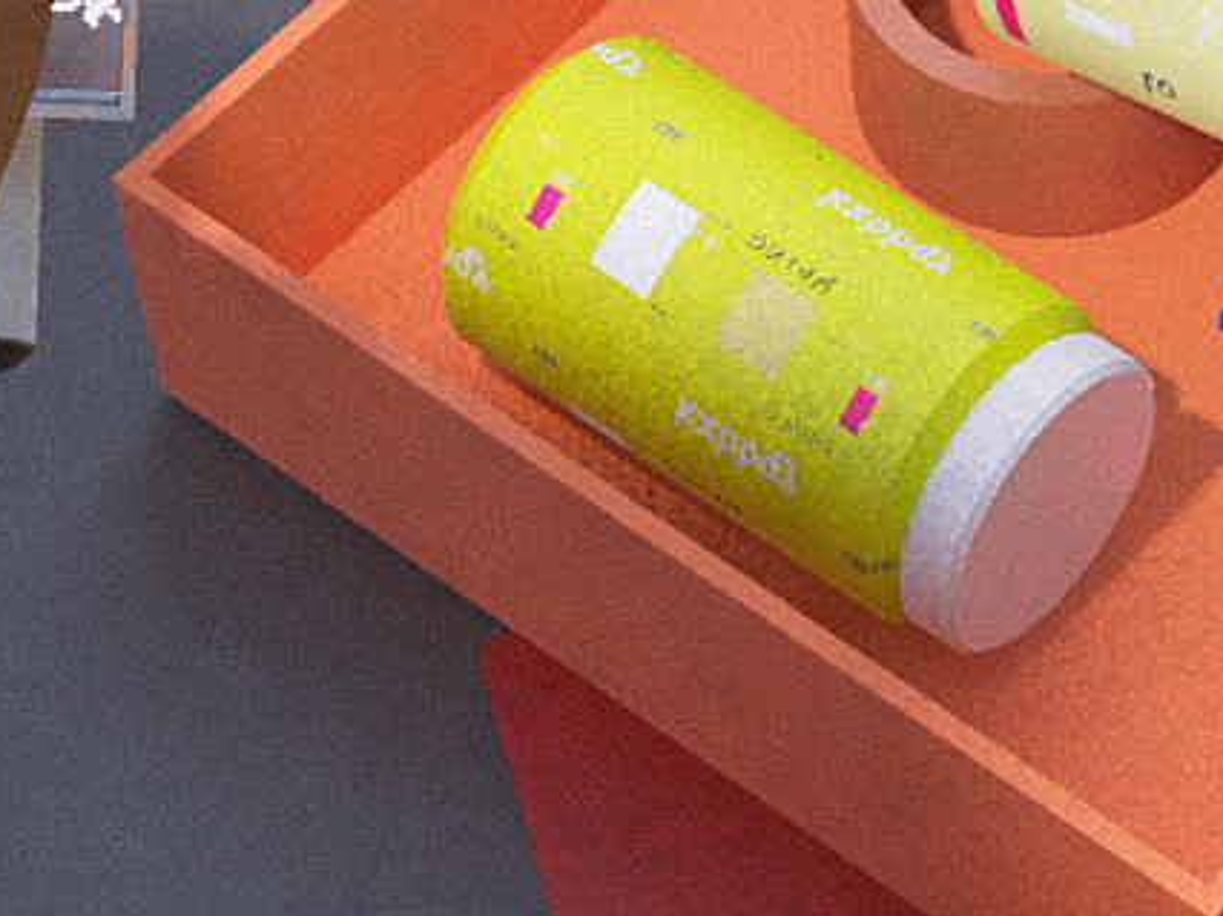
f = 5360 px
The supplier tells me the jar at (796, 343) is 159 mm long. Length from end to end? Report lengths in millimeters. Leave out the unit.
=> 159
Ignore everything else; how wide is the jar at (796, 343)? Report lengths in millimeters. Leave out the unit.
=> 78
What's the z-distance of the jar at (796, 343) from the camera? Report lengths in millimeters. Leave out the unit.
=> 1130
